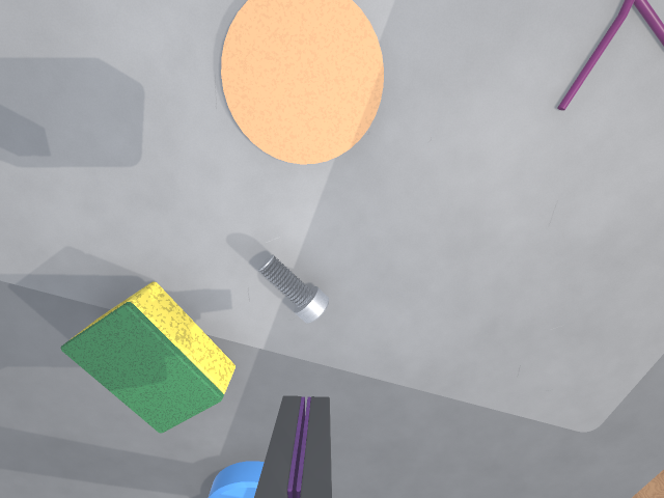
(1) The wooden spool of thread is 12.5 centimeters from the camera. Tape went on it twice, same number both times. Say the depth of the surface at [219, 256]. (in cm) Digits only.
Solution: 21.4
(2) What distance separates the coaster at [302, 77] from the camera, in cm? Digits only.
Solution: 17.1
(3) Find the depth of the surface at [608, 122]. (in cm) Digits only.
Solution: 18.6
